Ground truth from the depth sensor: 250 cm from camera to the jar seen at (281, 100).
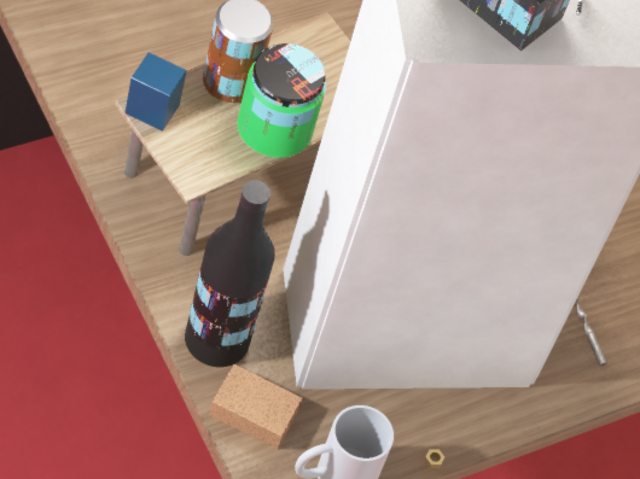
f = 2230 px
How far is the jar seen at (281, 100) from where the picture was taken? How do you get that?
Distance ~ 250.0 cm (given)
Answer: 250.0 cm
